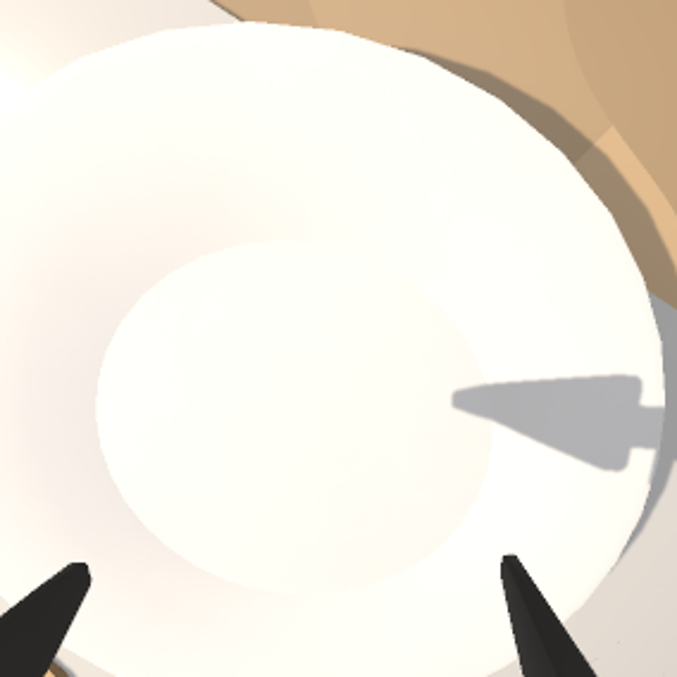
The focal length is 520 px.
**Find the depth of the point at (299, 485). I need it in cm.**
Relative to the camera, the point at (299, 485) sits at a depth of 17cm.

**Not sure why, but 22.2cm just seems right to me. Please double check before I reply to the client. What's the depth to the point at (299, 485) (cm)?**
In camera coordinates, the point at (299, 485) has a depth of 17cm.

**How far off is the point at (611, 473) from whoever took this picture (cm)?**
The z-distance from the camera to the point at (611, 473) is 14.6cm.

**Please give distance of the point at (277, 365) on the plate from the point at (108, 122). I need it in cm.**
Between the point at (277, 365) on the plate and the point at (108, 122), the distance is 7.2cm.

